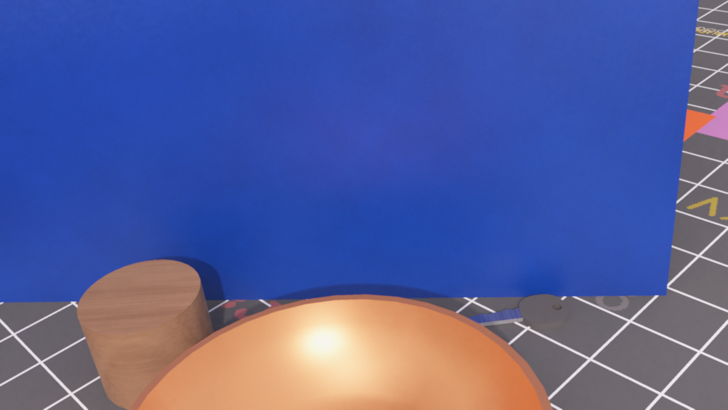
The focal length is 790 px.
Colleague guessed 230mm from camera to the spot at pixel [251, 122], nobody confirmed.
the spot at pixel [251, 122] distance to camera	317mm
